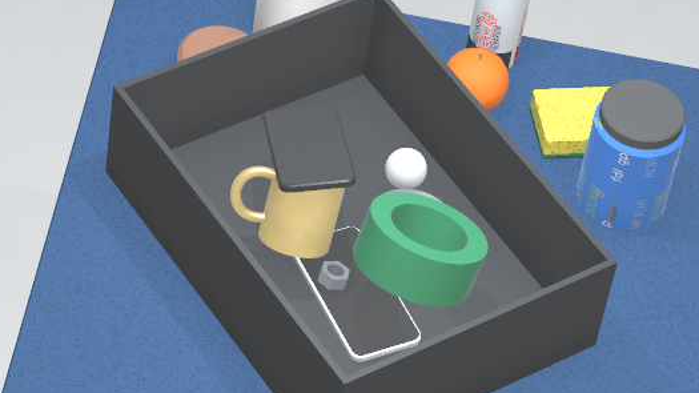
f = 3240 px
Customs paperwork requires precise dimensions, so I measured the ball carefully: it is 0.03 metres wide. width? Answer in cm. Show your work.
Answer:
True size = 3.0 cm (from the question)
No estimate is needed, so the answer is 3.0 cm.
